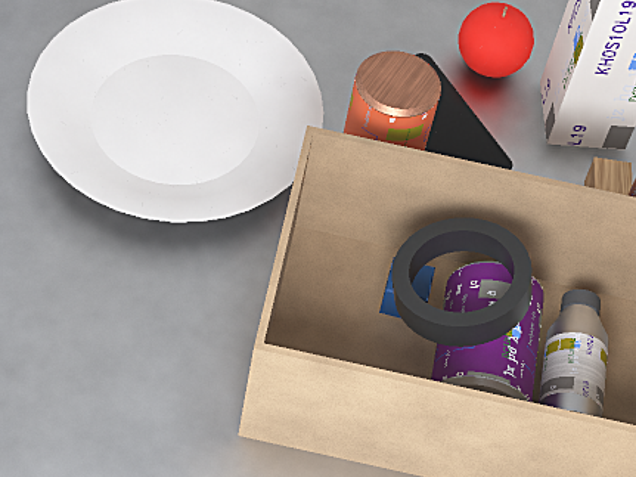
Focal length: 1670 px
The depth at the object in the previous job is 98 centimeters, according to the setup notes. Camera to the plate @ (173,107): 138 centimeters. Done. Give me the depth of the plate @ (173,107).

From what you told me, 138 centimeters.

